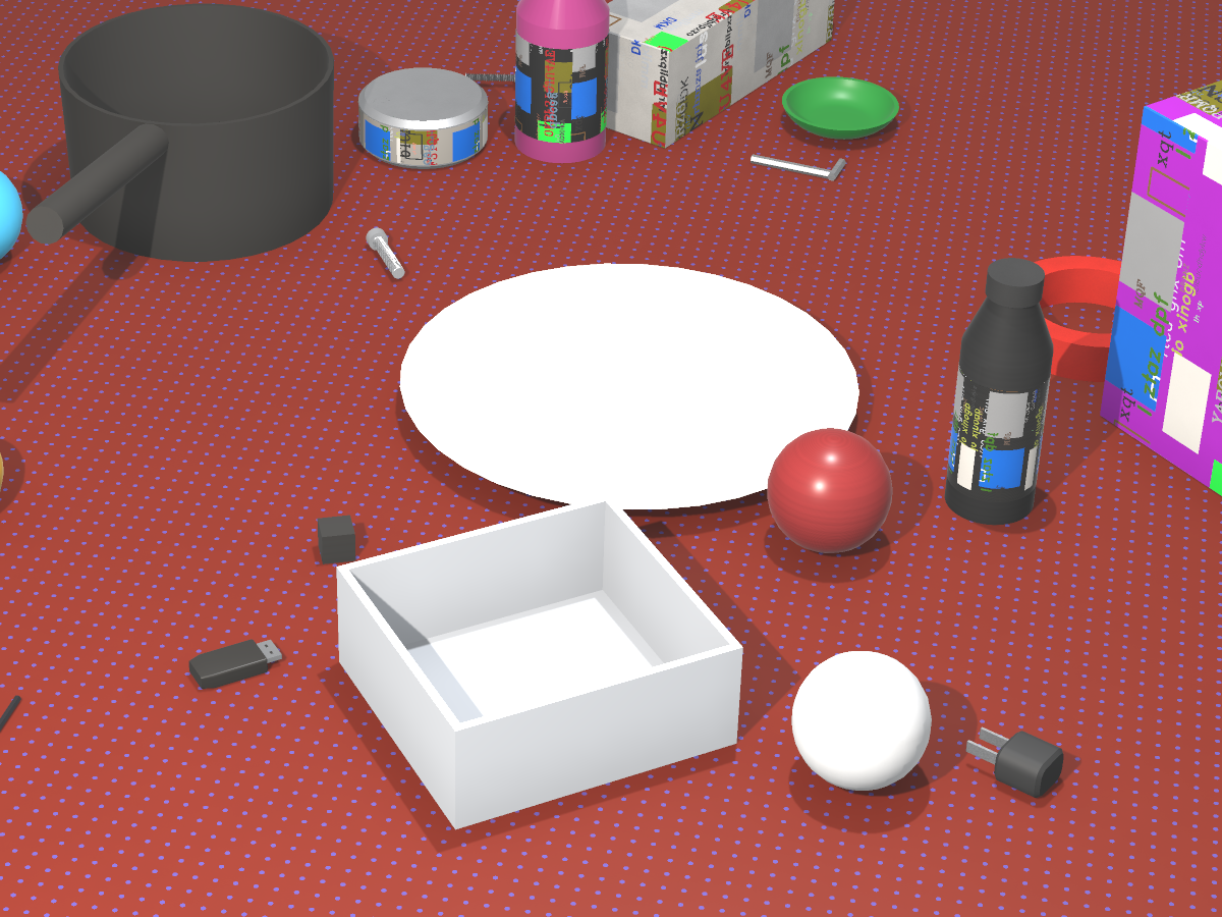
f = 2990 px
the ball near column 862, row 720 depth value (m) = 1.4
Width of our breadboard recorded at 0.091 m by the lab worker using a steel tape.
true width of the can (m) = 0.08
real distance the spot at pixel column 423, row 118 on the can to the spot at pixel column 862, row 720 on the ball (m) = 0.68
